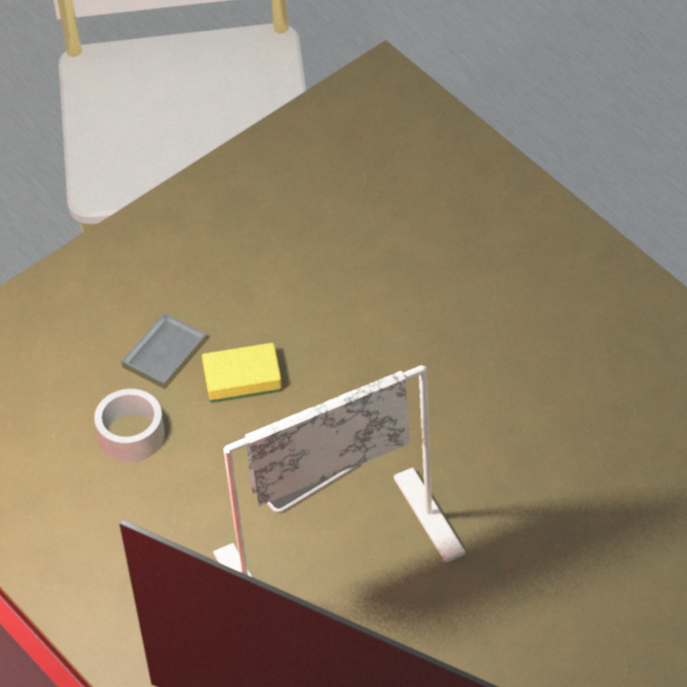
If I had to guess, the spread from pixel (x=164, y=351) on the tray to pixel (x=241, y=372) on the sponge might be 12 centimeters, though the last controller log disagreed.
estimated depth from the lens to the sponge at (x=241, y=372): 403 centimeters
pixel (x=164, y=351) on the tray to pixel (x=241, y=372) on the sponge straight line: 14 centimeters
